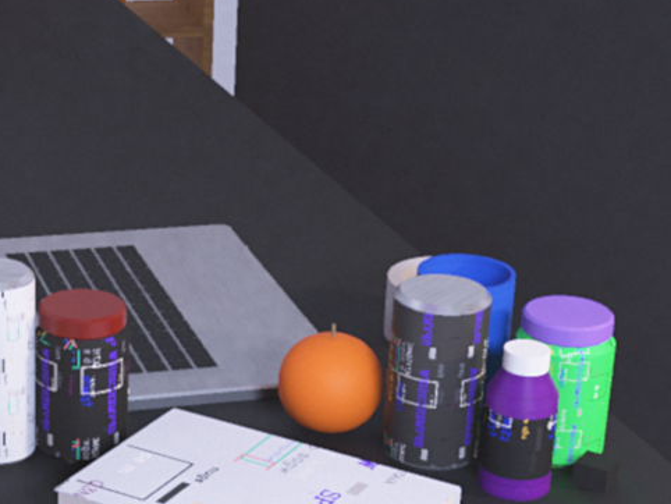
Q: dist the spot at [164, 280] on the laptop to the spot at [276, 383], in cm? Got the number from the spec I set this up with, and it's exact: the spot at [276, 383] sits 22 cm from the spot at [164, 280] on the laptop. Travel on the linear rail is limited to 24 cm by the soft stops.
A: It's 22 centimetres.
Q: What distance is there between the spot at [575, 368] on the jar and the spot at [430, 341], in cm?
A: I get 10 centimetres.
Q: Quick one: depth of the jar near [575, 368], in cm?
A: 138 centimetres.
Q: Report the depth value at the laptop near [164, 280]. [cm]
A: That's 167 centimetres.
